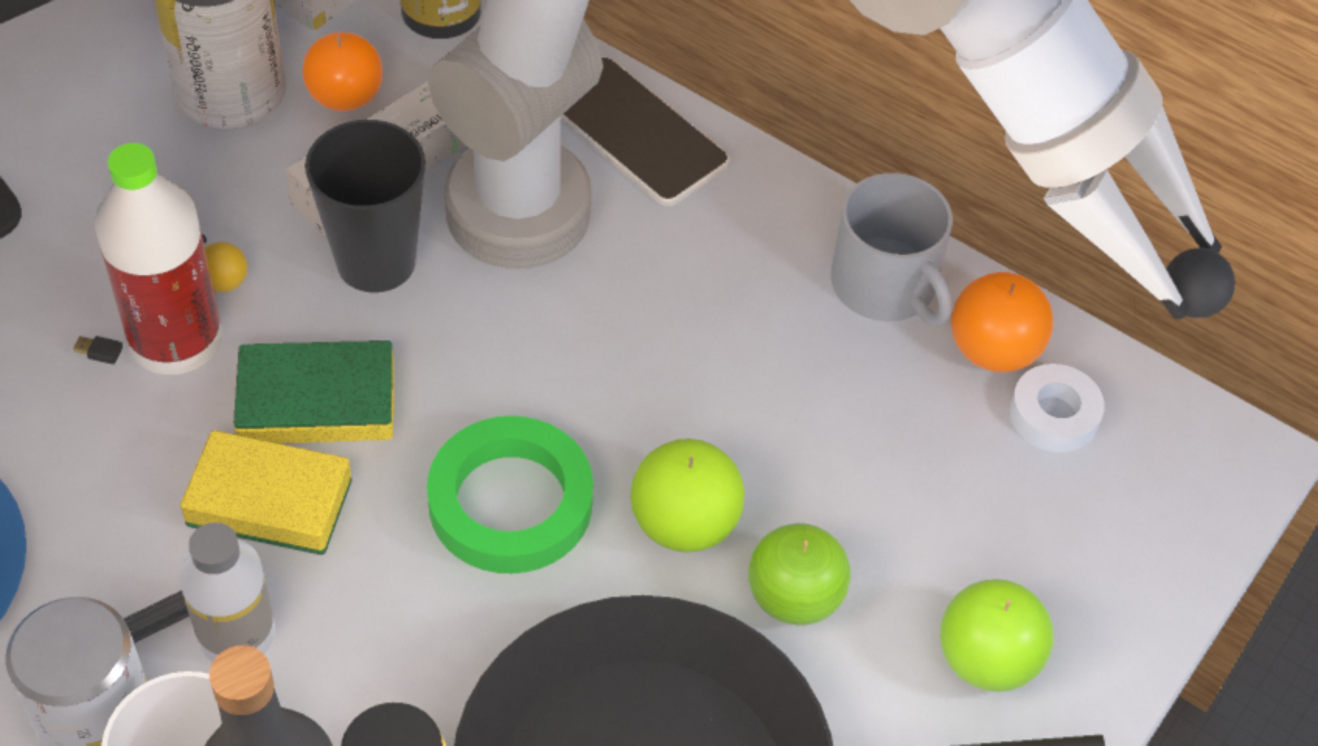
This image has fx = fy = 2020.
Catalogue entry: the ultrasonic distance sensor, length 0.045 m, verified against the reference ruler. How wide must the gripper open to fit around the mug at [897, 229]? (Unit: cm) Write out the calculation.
Depth: about 148.4 cm
Opposite edges: (836, 242), (943, 252)
Size in pixels = sqrt((943 - 836)^2 + (252 - 242)^2) = 107 px
Physical size = depth * size in pixels / focal length = 148.4 * 107 / 2020 = 7.9 cm
